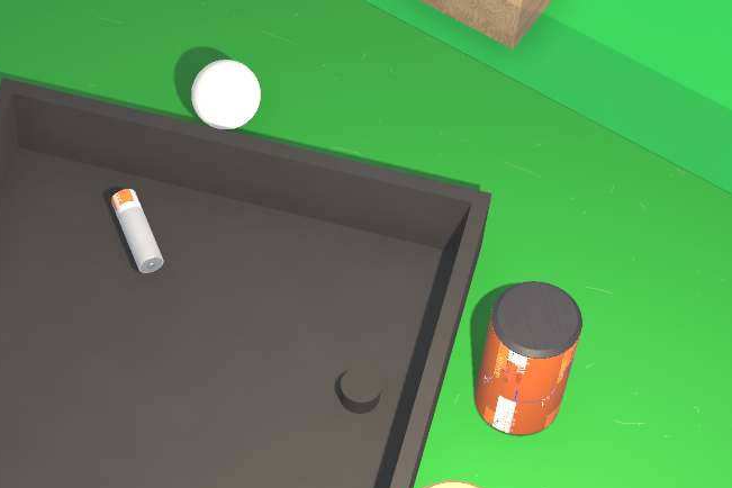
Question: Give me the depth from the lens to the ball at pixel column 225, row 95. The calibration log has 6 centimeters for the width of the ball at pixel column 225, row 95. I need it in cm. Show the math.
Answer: Real span ~ 6.0 cm (your figure)
Edges: (201, 118), (250, 70)
Span in the image = sqrt((250 - 201)**2 + (118 - 70)**2) = 69 px
Focal length ~ 2290 px
Depth = focal length * real span / span in the image = 2290 * 6.0 / 69 = 199.1 cm
